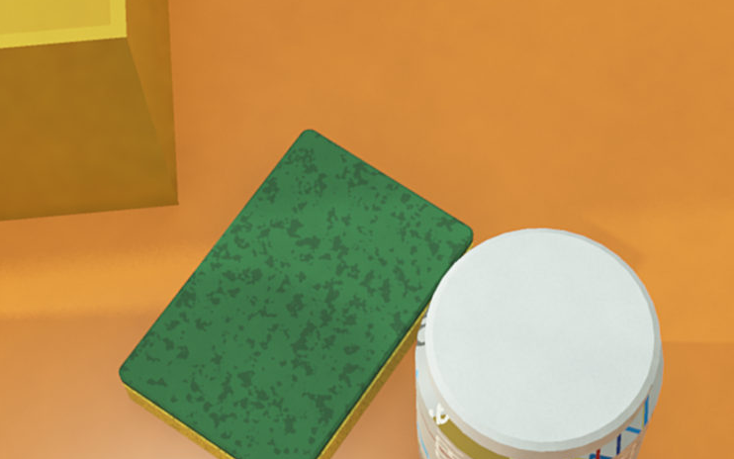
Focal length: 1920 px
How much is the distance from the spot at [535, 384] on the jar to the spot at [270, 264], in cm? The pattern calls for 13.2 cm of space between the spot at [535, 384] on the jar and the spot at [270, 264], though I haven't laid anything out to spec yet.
12.9 cm.
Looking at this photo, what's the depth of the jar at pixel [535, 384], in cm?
51 cm.
